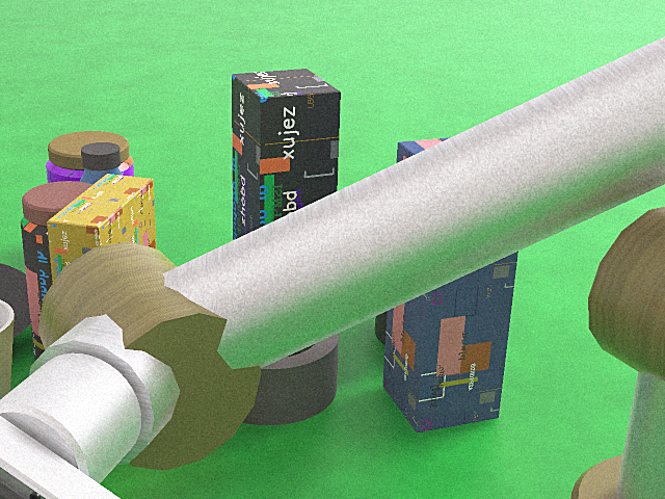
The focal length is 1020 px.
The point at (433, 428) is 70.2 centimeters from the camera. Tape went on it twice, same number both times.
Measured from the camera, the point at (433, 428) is 70.2 centimeters away.
